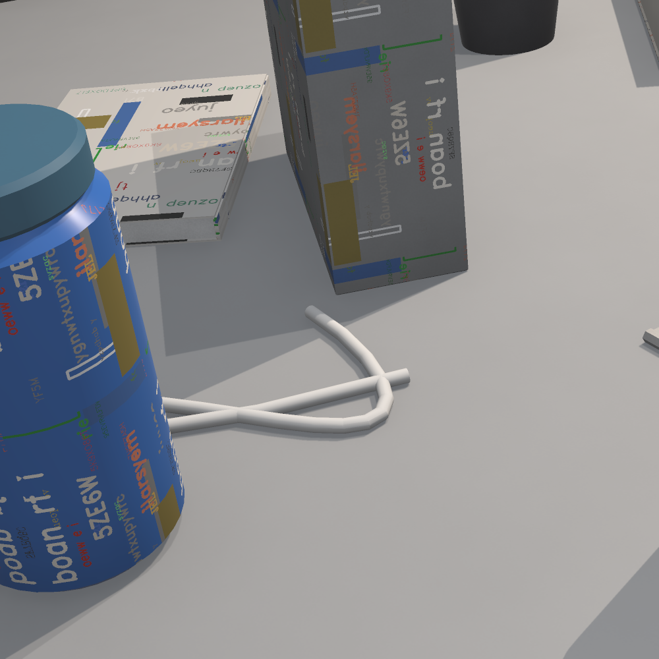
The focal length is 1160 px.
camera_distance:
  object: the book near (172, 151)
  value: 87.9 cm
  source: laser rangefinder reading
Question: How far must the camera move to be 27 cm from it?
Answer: 60.9 cm

